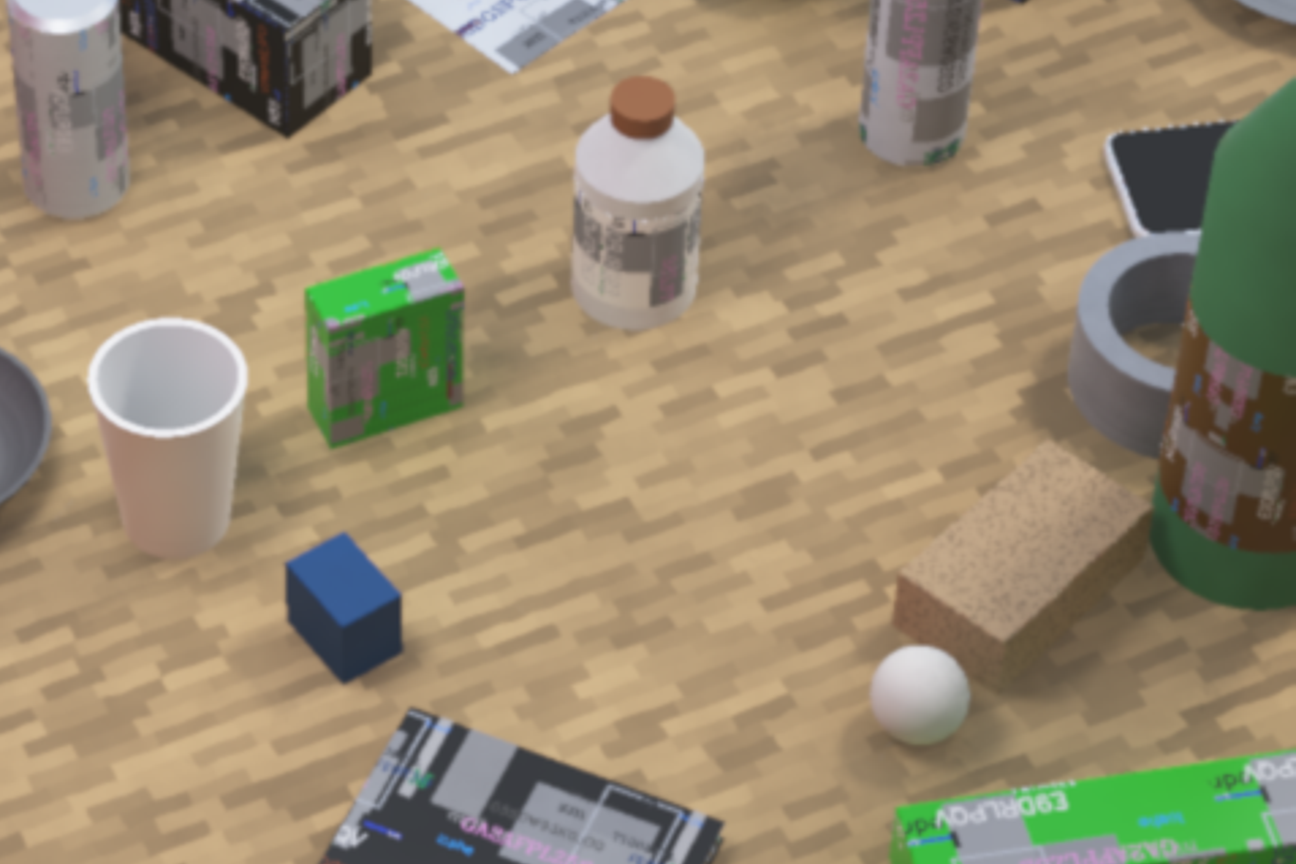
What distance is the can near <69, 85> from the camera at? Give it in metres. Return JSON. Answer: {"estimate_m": 2.09}
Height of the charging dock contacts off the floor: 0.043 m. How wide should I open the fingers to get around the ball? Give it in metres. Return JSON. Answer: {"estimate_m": 0.04}
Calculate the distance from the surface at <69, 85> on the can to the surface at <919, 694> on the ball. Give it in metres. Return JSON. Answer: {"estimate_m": 0.5}
